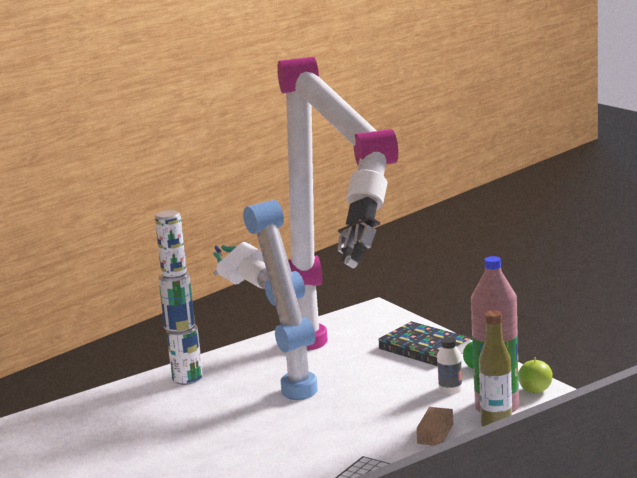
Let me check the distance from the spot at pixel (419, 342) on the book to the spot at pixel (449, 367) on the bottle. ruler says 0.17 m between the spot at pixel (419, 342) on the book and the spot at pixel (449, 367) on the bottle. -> 0.17 m
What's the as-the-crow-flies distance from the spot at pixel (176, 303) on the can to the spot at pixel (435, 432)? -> 0.48 m
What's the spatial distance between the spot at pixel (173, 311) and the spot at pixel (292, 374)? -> 0.22 m
